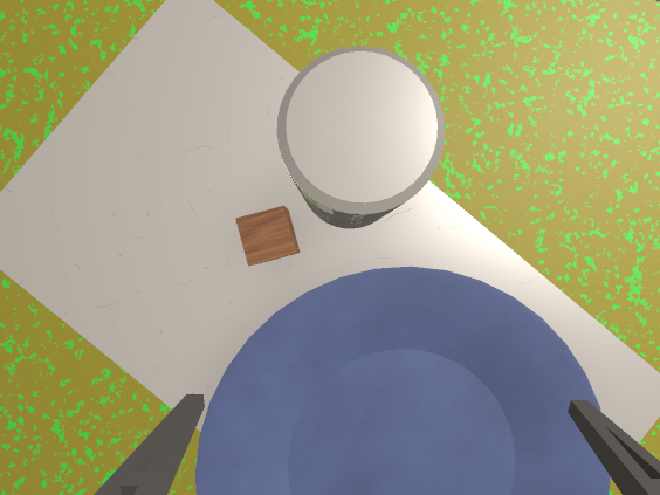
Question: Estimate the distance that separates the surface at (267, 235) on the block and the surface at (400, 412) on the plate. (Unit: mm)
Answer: about 148 millimeters

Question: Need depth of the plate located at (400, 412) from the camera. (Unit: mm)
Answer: about 268 millimeters

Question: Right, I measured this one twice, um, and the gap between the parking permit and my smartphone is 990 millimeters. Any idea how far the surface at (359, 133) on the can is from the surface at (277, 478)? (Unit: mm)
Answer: about 232 millimeters

